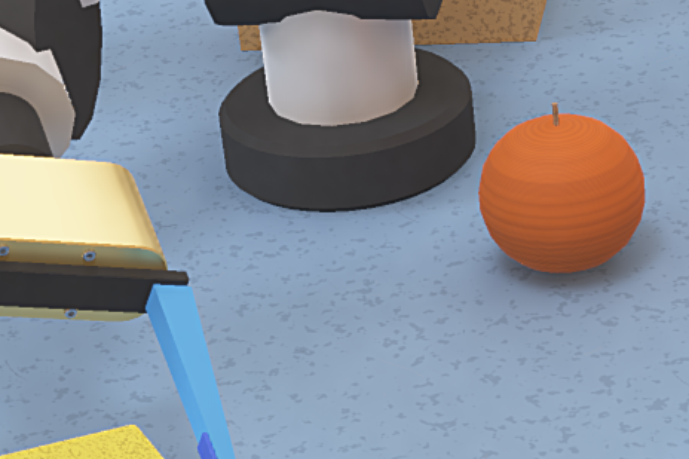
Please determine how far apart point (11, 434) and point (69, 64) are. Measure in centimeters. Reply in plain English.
Looks like 15.7 centimetres.
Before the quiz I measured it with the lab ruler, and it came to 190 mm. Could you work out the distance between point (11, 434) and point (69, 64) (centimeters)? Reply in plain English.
It comes to 19 centimetres.
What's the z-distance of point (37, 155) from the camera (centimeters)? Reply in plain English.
The depth is 124.8 centimetres.
